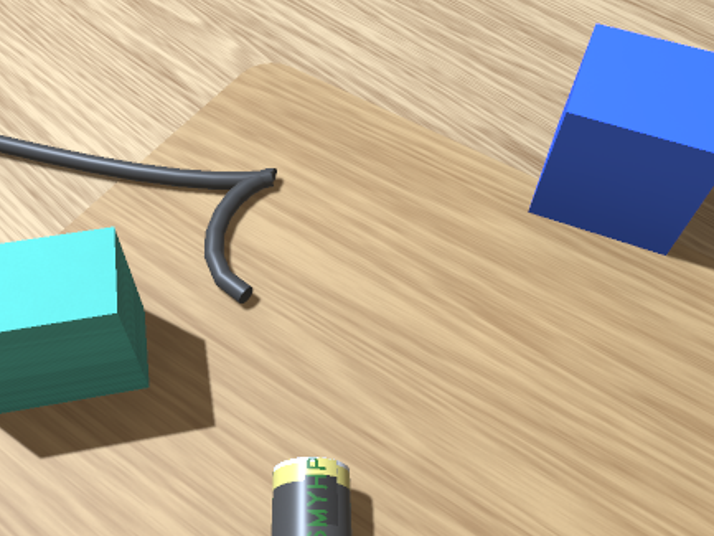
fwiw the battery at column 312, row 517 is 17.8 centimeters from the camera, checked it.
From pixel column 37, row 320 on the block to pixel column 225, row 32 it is 19 centimeters.
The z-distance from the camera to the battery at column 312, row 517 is 17.8 centimeters.
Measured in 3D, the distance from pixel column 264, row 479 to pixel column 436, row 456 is 5.1 centimeters.
